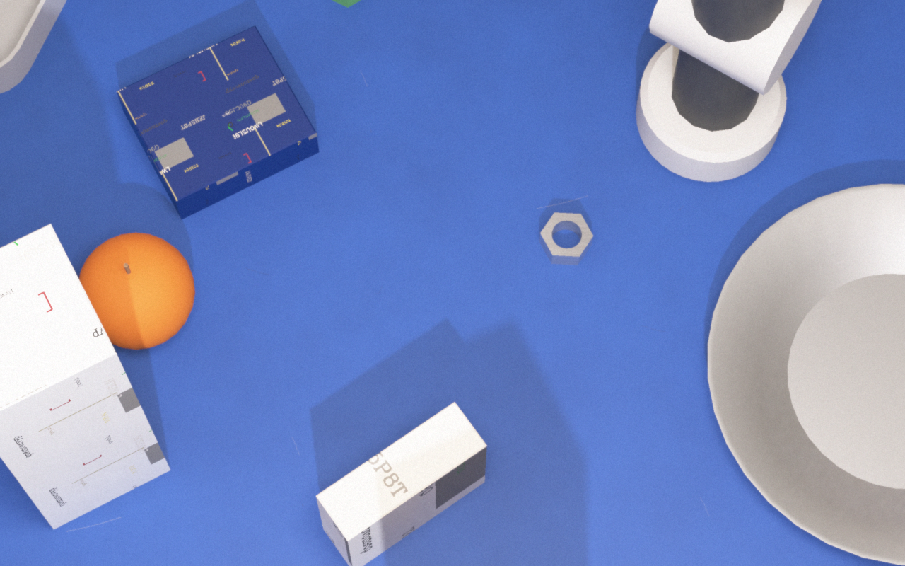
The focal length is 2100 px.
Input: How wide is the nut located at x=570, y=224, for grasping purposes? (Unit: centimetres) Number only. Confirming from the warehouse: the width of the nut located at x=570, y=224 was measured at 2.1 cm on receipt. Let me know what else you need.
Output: 2.1
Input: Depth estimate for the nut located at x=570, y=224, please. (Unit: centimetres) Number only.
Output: 84.9
